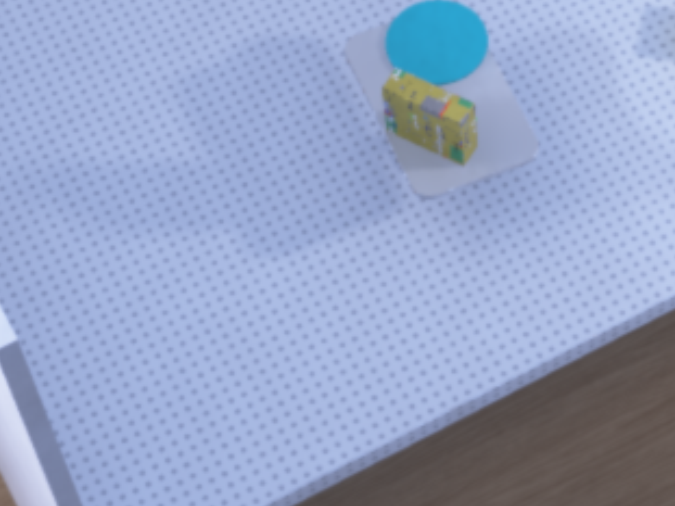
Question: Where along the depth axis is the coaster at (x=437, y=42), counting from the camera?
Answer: 9 feet

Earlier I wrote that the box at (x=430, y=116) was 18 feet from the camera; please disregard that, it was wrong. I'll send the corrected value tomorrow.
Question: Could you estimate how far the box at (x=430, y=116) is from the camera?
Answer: 8 feet

